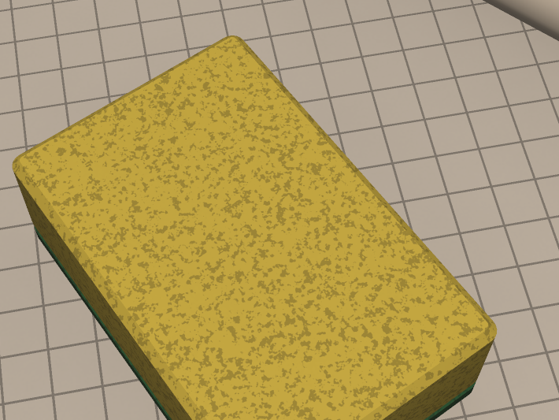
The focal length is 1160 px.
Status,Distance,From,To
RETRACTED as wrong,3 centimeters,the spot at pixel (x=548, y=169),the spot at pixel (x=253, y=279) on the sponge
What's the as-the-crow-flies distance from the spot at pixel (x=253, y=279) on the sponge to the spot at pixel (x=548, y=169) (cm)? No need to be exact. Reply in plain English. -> Roughly 9 centimeters in a straight line.
